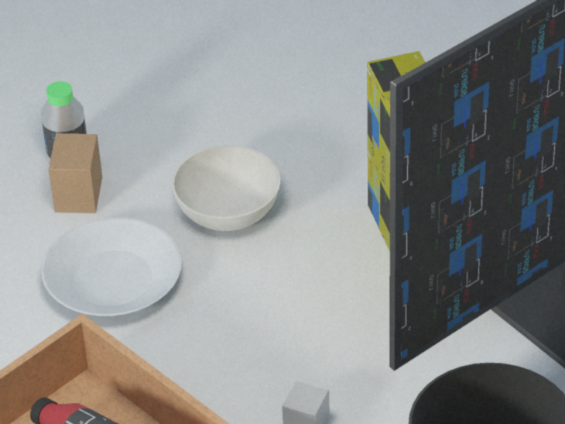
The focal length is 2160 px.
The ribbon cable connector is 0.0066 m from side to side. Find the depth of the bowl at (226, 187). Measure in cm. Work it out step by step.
Physical span ≈ 12.3 cm
Edges: (172, 187), (279, 187)
Apparent span = 279 - 172 = 107 px
Depth = focal length × physical span / apparent span = 2160 × 12.3 / 107 = 248.3 cm
